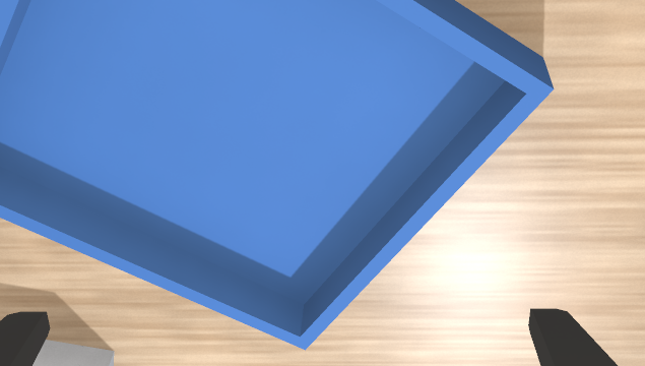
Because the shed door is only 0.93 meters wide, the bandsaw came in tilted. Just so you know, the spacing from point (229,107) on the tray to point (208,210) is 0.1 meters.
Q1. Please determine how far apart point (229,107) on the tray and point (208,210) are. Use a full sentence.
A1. In the real scene, point (229,107) on the tray and point (208,210) are separated by 0.1 meters, point to point.

